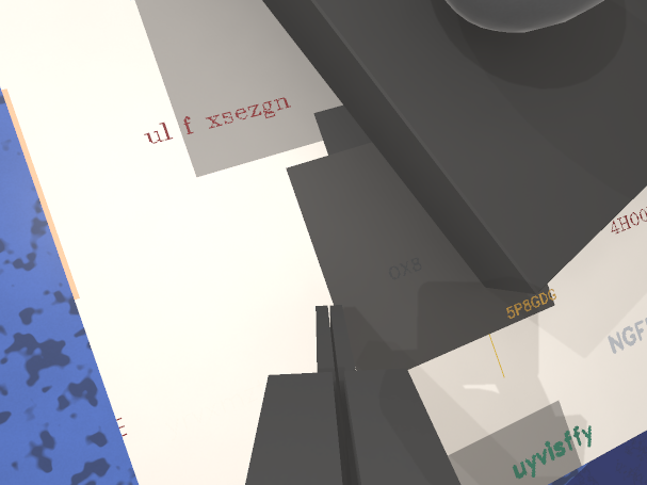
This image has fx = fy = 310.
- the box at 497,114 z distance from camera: 11.4 centimetres.
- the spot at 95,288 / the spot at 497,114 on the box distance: 16.4 centimetres.
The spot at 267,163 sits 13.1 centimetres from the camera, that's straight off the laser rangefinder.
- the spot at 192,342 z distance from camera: 12.3 centimetres.
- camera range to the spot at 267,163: 13.1 centimetres.
